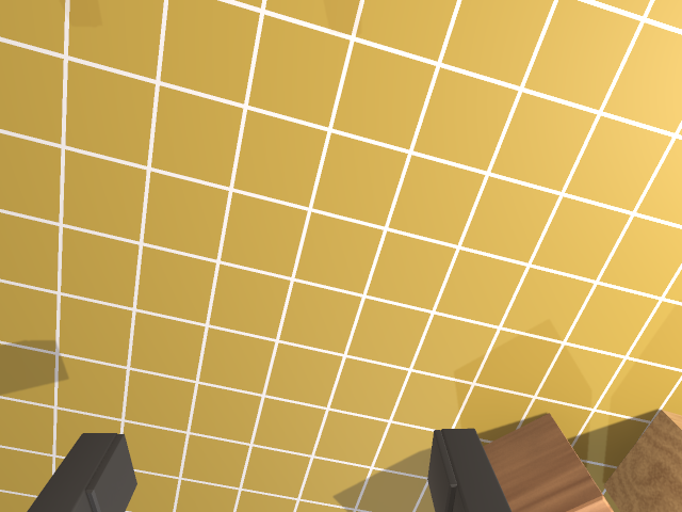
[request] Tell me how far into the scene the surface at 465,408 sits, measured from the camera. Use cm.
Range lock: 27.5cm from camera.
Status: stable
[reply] 27.5cm
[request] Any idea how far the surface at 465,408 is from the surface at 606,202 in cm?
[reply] 14.6cm
